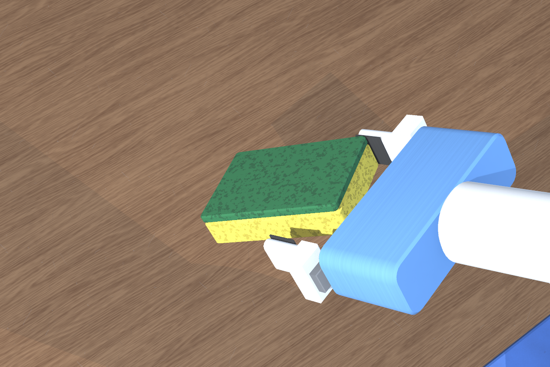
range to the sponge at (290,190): 62.8 centimeters
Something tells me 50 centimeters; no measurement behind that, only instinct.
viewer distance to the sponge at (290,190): 62.8 centimeters
